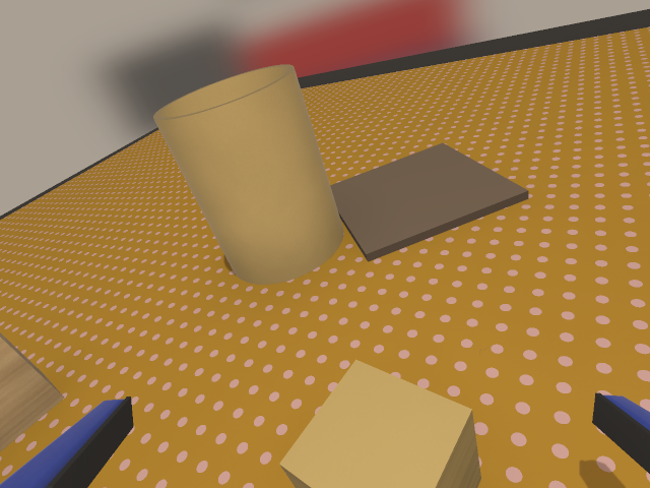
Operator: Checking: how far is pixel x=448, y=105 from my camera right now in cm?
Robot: 37 cm
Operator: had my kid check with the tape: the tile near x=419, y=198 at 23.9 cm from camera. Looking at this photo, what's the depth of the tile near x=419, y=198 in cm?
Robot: 23.9 cm
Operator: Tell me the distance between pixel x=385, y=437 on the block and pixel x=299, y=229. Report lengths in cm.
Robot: 12.5 cm
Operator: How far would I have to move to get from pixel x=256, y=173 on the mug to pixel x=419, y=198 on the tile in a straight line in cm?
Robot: 10.4 cm
